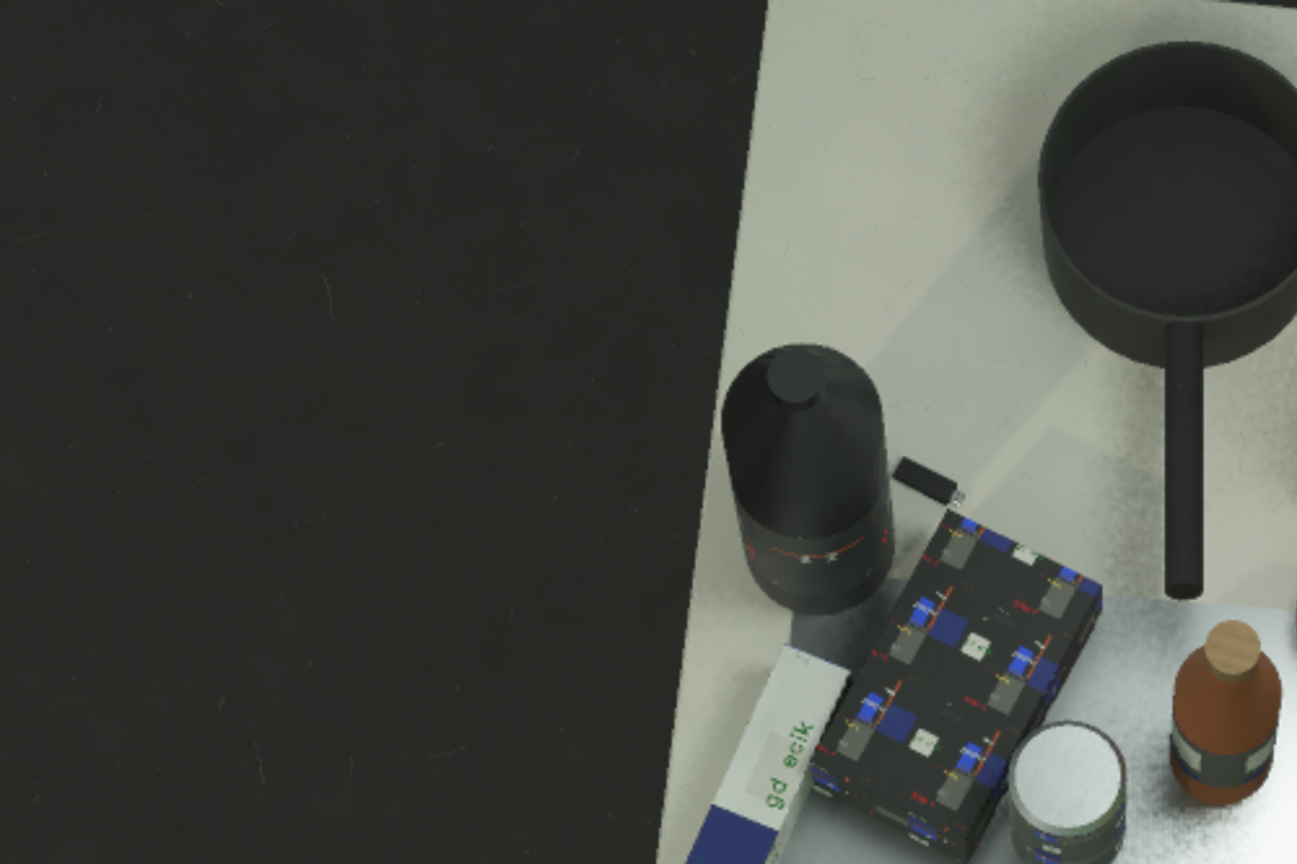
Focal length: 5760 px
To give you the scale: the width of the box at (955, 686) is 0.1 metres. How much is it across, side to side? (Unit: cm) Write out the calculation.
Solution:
Real span = 10.0 cm (given)
There's nothing to calculate: the width is 10.0 cm.
